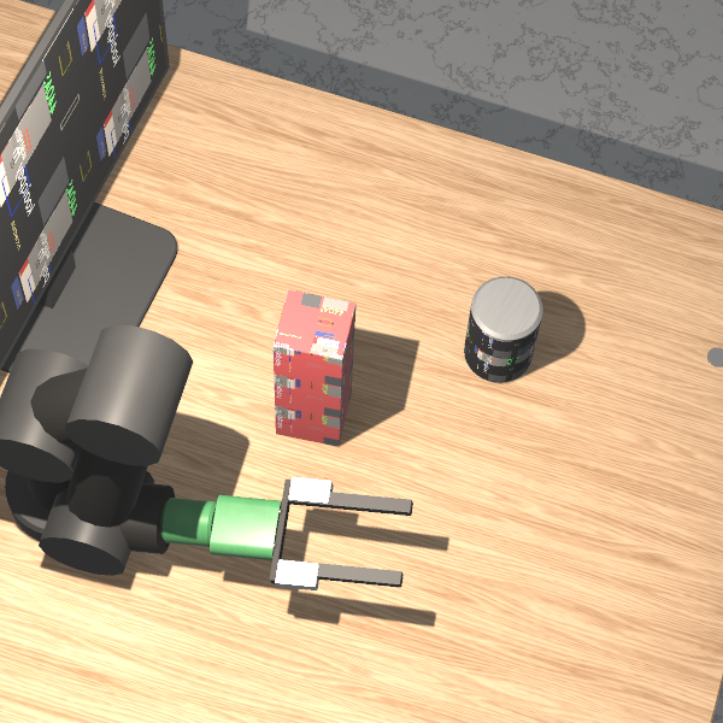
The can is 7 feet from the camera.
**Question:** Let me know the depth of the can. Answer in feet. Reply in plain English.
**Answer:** The camera sees the can at a depth of 7 feet.

